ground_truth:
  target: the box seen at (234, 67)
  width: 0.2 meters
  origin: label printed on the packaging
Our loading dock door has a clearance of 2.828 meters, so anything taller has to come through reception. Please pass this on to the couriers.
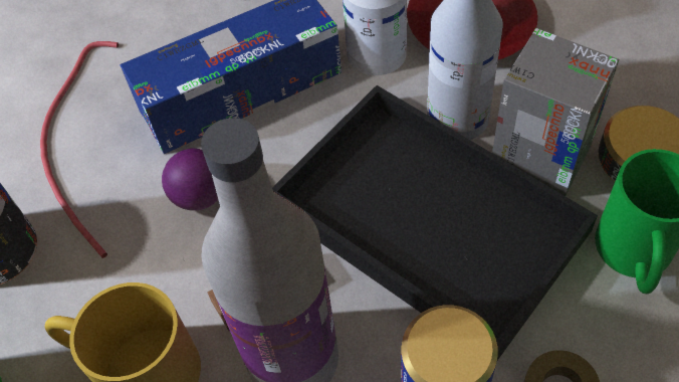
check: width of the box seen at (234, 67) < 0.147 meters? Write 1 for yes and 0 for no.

0

